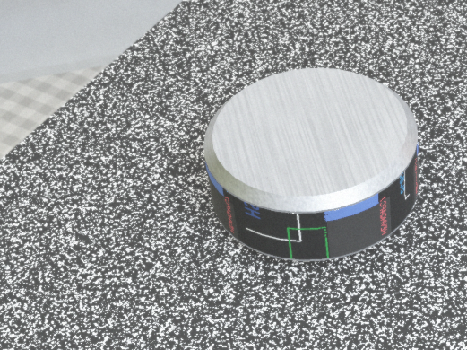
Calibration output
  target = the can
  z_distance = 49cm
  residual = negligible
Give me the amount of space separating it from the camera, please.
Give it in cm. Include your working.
Distance from the camera = 49.0 cm, as given
There's nothing to calculate: the depth is 49.0 cm.
